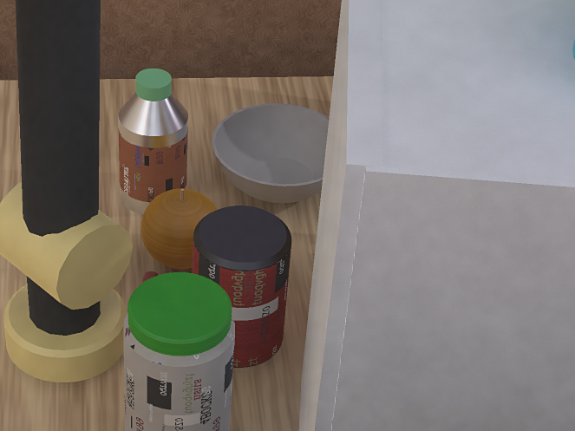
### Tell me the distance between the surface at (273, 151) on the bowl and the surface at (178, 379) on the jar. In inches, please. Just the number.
16.6

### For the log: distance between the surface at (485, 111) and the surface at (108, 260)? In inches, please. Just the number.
16.1

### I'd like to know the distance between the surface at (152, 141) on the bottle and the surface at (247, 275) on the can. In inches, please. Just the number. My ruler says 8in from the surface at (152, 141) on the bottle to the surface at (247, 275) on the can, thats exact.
8

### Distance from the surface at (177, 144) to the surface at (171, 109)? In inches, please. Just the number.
1.2

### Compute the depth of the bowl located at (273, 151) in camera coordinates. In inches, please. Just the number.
50.7

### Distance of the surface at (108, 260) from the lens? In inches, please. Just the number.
39.8

